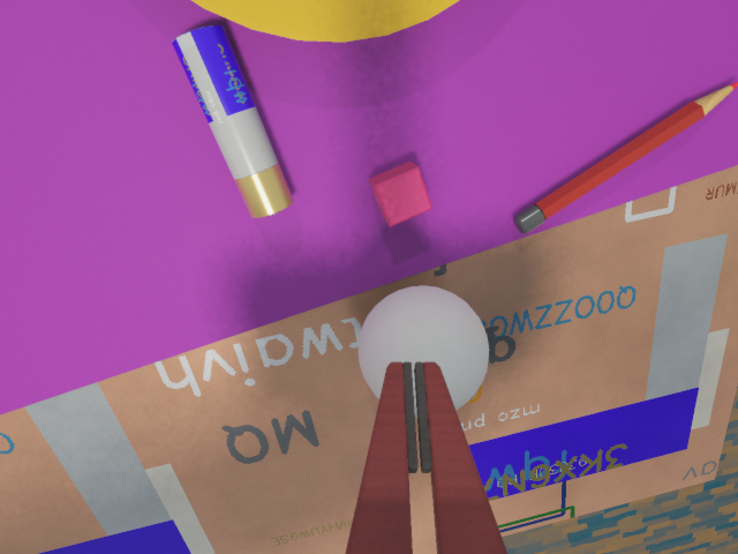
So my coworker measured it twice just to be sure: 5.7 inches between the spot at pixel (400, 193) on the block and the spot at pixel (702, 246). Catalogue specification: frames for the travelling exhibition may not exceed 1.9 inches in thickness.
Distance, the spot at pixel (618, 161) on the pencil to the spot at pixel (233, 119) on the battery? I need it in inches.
5.3
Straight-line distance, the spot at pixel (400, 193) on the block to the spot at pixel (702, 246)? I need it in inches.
5.7
